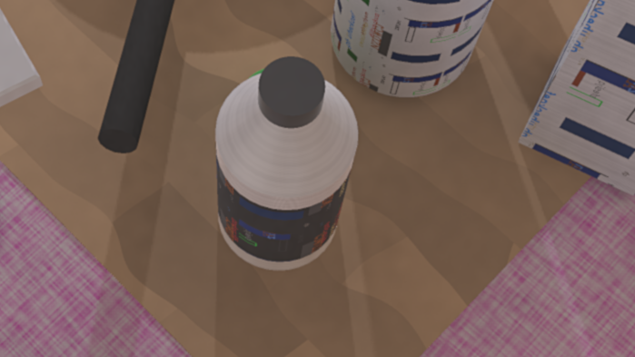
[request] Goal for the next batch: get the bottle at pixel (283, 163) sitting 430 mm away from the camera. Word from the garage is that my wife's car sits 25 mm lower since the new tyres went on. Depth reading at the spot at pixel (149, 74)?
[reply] Its depth is about 585 mm.
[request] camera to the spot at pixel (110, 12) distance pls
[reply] Looks like 672 mm.
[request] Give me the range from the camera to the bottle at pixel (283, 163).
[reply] About 503 mm.
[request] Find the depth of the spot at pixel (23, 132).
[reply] The depth is 635 mm.
